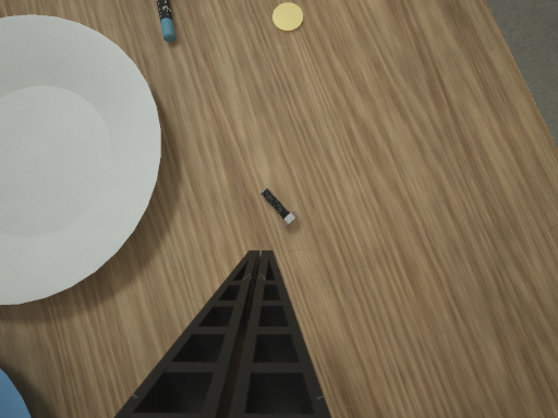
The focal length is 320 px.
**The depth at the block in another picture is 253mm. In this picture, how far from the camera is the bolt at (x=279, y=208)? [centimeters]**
19

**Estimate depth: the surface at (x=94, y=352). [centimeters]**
19

